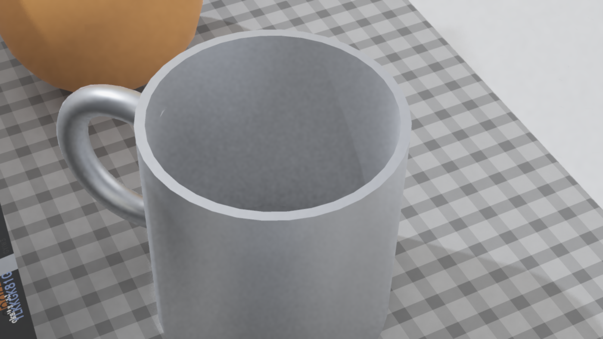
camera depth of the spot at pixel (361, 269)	30.7 cm
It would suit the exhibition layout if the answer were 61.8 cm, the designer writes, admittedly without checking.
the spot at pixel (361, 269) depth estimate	30.7 cm
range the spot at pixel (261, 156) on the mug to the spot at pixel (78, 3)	8.4 cm
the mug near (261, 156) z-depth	36.6 cm
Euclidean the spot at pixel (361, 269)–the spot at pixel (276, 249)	3.3 cm
